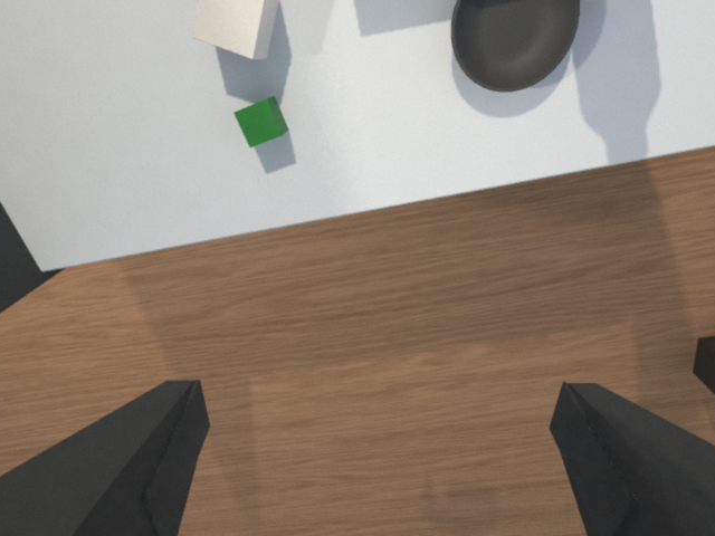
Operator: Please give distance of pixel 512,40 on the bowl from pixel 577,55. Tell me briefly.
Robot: It comes to 55 mm.
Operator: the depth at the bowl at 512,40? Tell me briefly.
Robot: 340 mm or so.
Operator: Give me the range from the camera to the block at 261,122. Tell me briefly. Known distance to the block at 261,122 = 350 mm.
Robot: Depth: 350 mm.
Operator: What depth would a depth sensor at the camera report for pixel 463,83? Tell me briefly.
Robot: The depth is 359 mm.
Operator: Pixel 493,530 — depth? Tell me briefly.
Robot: That's 1653 mm.
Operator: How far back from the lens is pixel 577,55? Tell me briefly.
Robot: 346 mm.
